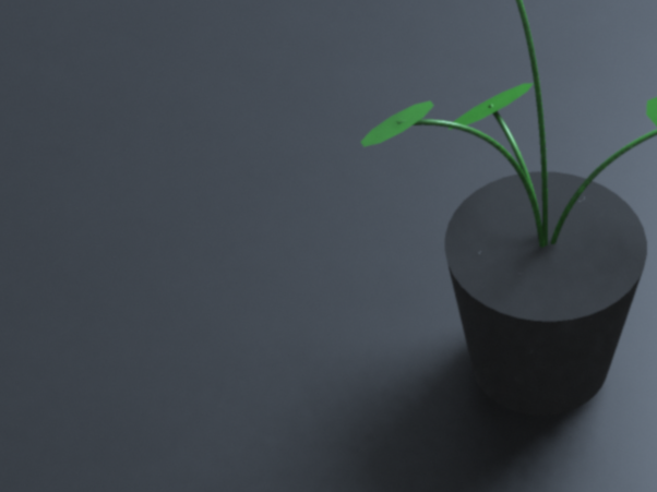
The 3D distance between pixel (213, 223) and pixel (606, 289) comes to 0.36 m.
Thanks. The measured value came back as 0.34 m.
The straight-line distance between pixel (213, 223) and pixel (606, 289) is 0.34 m.
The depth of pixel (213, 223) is 2.46 m.
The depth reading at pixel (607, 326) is 2.26 m.
